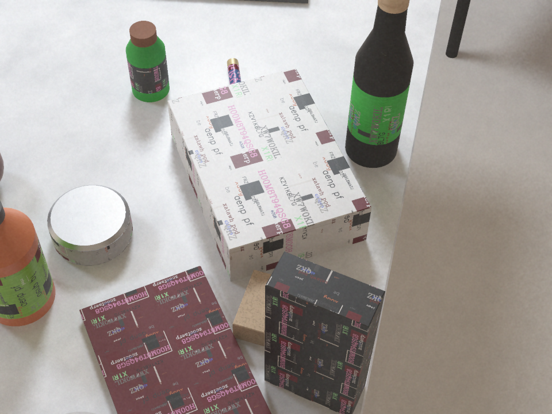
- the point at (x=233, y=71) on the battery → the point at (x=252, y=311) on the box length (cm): 34
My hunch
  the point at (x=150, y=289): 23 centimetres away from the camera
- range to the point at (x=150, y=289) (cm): 90
